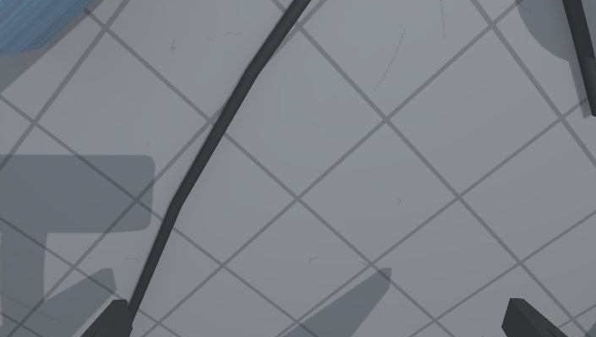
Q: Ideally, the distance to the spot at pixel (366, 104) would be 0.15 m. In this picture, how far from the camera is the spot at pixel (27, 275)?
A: About 0.155 m
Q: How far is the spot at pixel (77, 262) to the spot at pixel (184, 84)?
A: About 0.085 m
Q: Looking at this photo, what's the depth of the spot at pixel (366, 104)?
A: About 0.133 m
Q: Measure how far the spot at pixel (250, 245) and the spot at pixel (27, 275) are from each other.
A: About 0.091 m
